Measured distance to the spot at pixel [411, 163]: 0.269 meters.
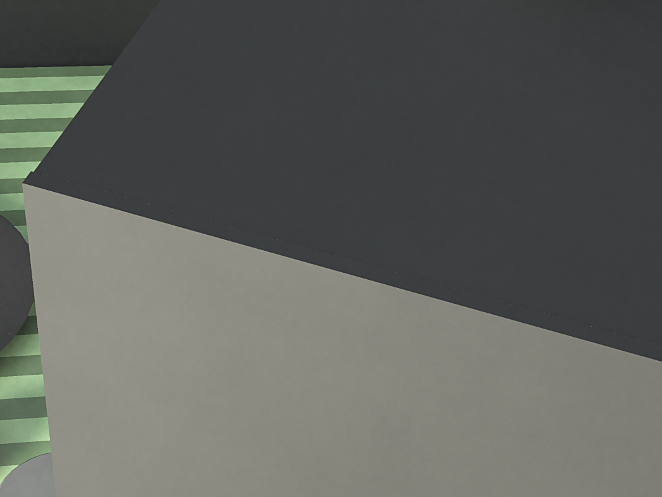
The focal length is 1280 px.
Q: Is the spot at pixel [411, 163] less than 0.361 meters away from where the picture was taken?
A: Yes.
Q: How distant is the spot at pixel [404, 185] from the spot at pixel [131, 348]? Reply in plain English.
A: Straight line: 0.07 meters.
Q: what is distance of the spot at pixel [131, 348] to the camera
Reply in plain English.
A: 0.279 meters.
